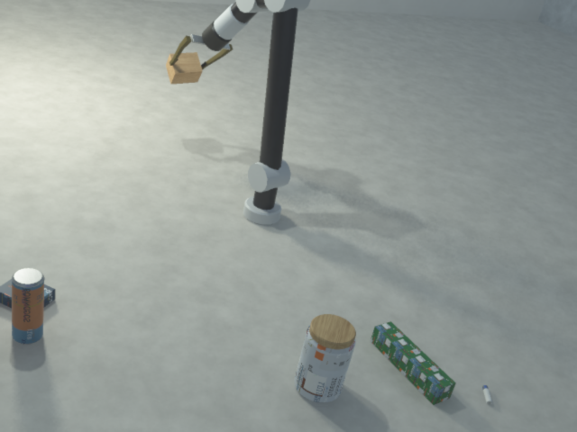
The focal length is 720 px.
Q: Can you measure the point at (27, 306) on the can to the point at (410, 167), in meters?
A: 1.36 metres
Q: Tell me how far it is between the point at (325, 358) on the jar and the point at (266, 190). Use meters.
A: 0.61 metres
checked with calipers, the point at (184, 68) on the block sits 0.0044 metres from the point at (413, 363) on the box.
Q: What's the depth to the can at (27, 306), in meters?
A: 1.23 metres
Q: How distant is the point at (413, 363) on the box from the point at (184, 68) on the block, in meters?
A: It looks closer to 0.99 metres, so I'd double-check that 0.0044 metres.
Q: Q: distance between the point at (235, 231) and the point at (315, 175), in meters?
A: 0.44 metres
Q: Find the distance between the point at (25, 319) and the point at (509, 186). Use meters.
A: 1.58 metres
